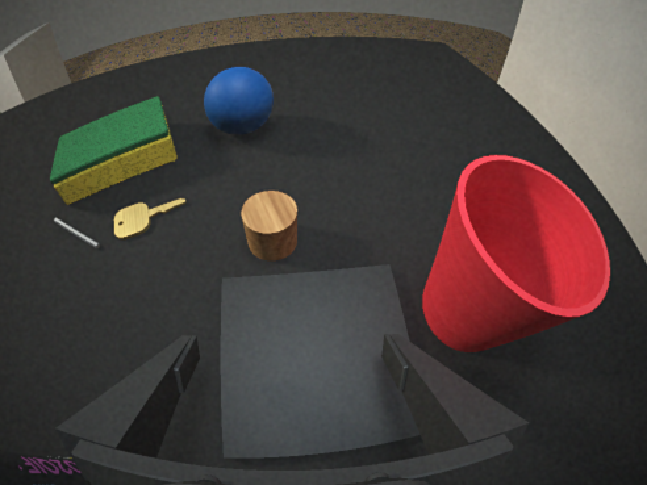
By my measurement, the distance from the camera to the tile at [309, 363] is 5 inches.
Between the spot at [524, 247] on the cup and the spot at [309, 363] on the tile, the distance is 5 inches.
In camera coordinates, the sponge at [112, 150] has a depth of 7 inches.
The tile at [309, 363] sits 5 inches from the camera.
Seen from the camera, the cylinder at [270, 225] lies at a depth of 6 inches.
